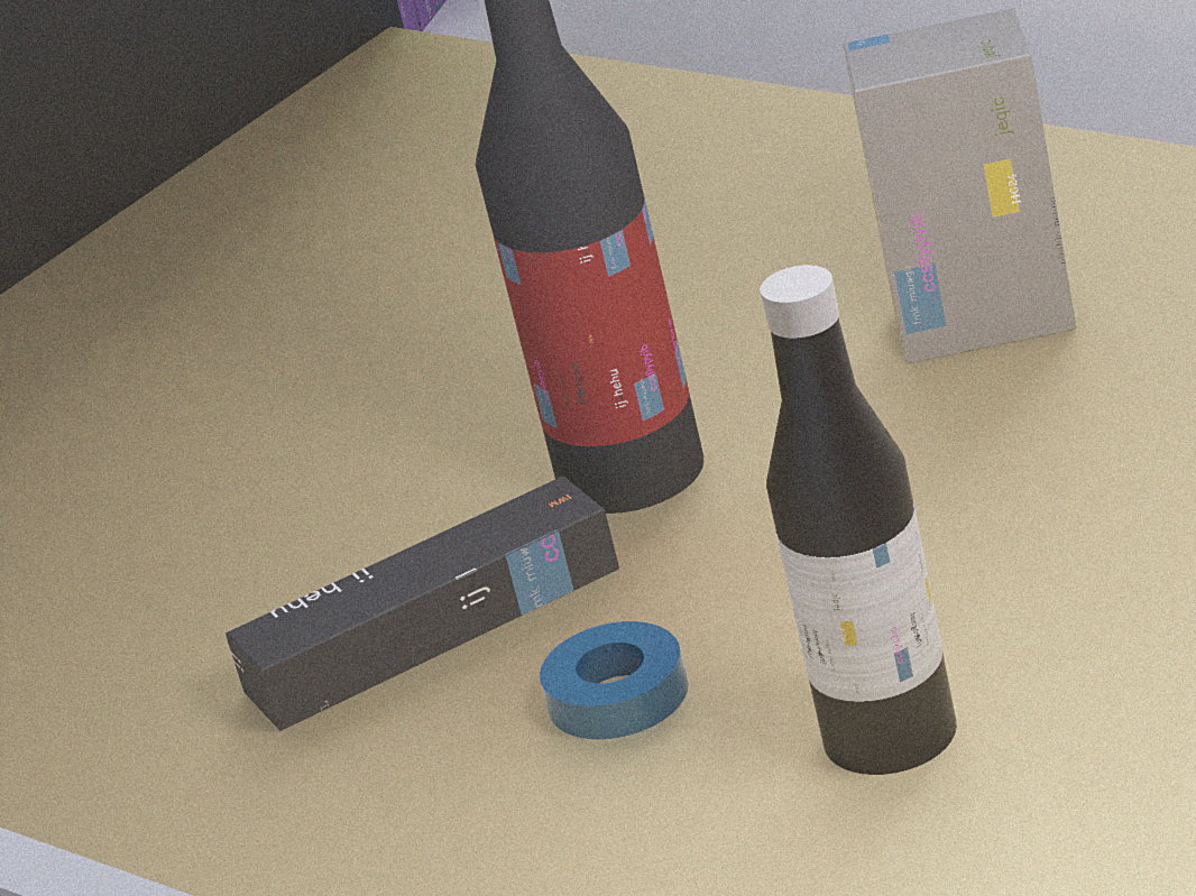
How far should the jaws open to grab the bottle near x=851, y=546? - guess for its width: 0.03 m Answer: 0.06 m
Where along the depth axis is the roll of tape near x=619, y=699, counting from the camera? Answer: 1.65 m
